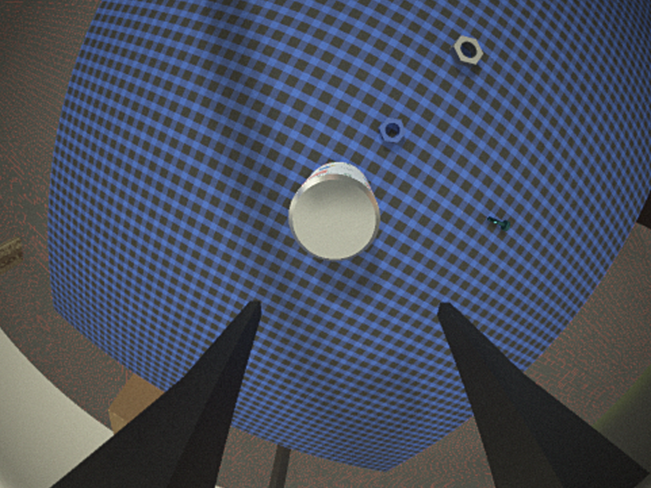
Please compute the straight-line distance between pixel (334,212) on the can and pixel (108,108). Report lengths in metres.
0.374 m
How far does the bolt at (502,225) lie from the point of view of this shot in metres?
0.311 m
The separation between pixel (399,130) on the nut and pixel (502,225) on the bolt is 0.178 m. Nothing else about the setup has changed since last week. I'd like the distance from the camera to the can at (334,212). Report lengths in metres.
0.219 m
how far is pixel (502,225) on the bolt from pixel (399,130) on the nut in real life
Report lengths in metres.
0.178 m
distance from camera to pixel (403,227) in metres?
0.333 m
